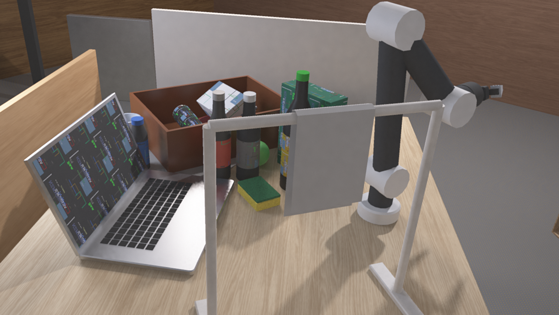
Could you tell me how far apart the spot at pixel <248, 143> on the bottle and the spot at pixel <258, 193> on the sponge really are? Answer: 0.132 m
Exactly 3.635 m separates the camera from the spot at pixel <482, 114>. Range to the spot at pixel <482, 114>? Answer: 3.635 m
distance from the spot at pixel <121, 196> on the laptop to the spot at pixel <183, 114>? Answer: 0.335 m
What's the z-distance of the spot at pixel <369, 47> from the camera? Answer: 1.713 m
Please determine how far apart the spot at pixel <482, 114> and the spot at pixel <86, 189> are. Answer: 3.306 m
